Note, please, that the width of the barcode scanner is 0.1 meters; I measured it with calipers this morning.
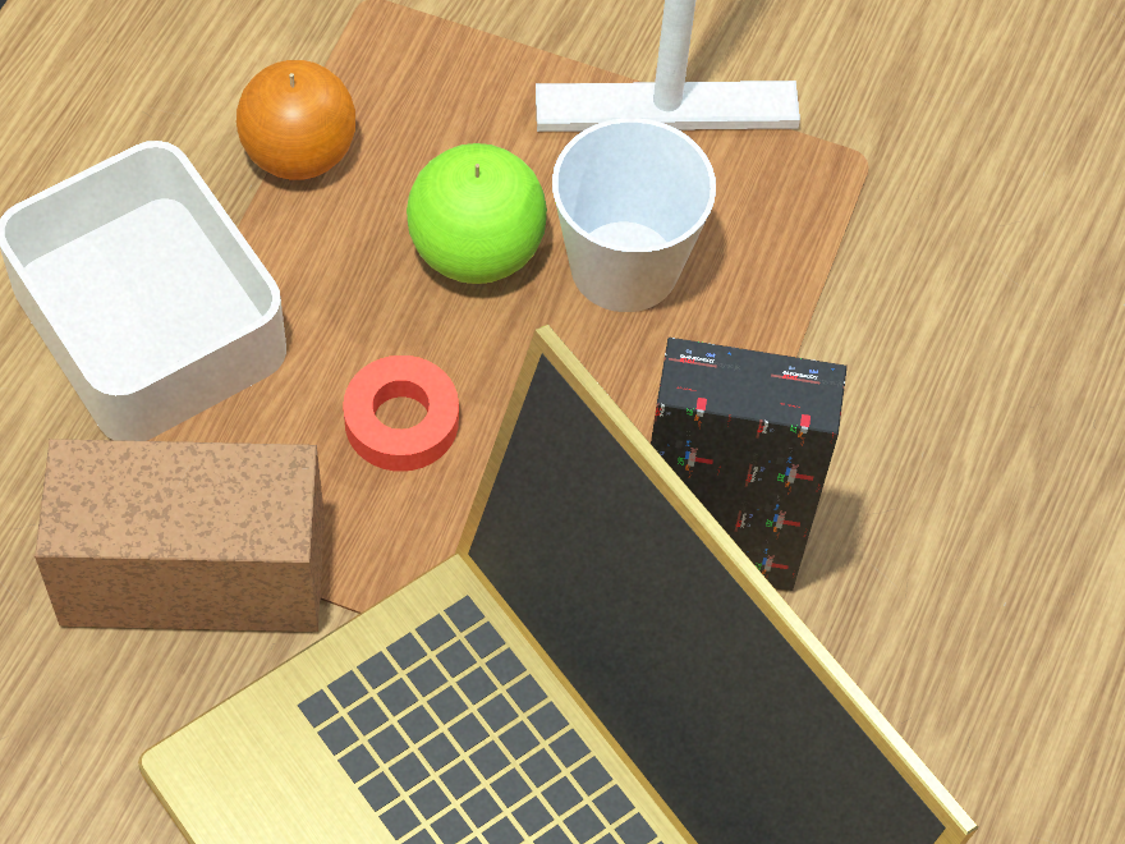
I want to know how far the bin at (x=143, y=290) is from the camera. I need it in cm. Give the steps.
Real size ≈ 12.6 cm
Opposite edges: (49, 350), (237, 229)
Size in the image = √((237 - 49)² + (350 - 229)²) = 224 px
Focal length ≈ 2340 px
Depth = focal length · real size / size in the image = 2340 · 12.6 / 224 = 131.6 cm
